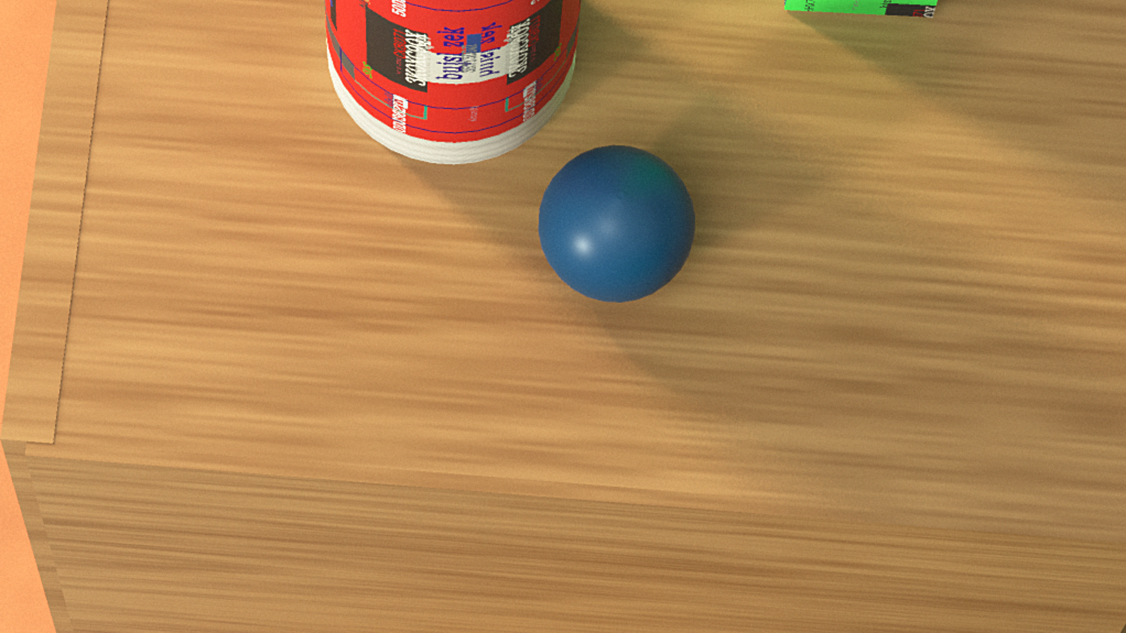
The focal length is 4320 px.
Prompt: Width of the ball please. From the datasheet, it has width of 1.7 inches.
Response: In reality, the ball is 1.7 inches wide.

